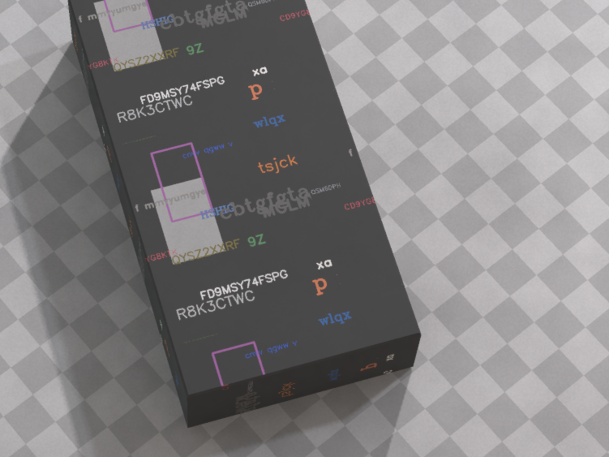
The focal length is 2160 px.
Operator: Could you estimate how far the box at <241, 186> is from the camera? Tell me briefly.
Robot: Roughly 32.2 inches.
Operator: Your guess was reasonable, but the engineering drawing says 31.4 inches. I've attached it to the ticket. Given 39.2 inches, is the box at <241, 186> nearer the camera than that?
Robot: Yes.
